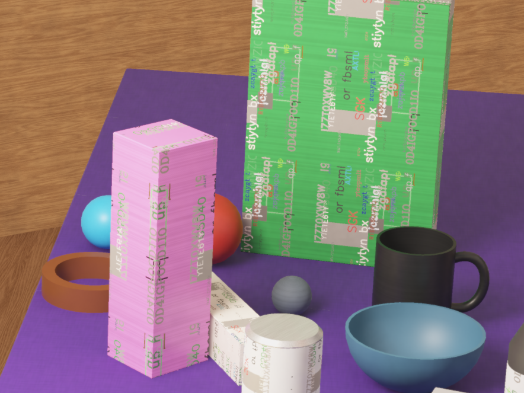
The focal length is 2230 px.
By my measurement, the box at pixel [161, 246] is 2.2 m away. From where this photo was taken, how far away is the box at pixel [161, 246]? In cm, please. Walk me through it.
Distance from the camera = 220.0 cm (given)
There's nothing to calculate: the depth is 220.0 cm.
